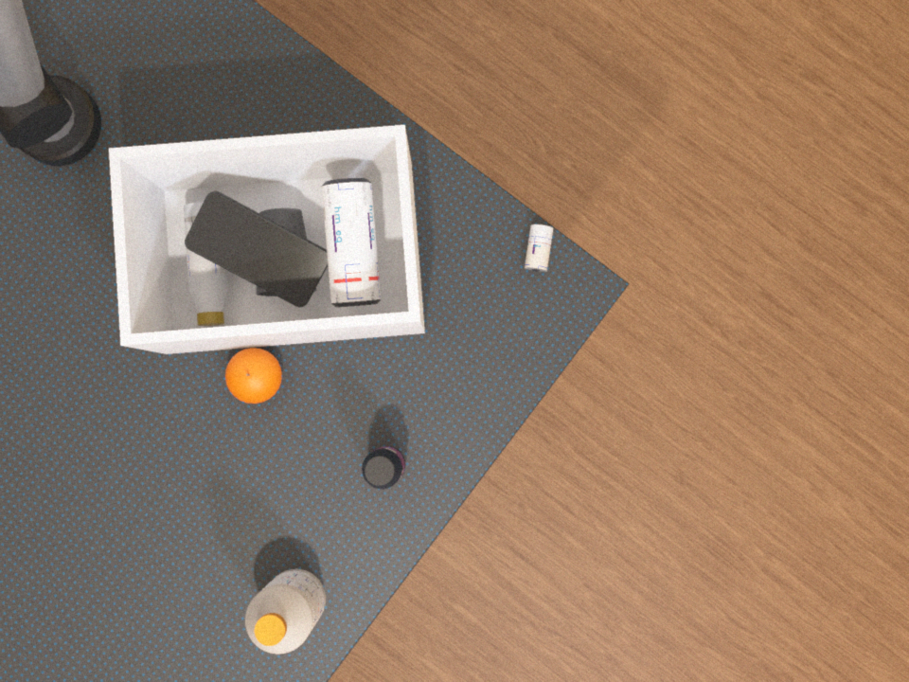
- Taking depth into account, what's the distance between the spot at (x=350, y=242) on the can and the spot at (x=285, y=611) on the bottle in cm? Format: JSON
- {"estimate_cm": 38.3}
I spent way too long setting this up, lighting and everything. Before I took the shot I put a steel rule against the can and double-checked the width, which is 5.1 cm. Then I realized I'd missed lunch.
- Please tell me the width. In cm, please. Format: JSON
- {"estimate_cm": 5.1}
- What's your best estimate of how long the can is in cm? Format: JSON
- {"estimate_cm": 13.4}
